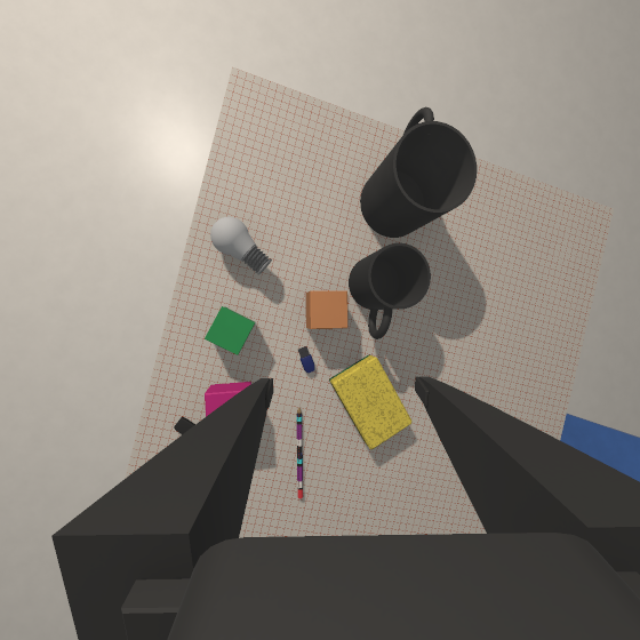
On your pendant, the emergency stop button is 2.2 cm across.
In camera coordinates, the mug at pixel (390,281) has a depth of 43.6 cm.
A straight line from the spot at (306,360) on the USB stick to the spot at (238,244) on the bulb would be 16.3 cm long.
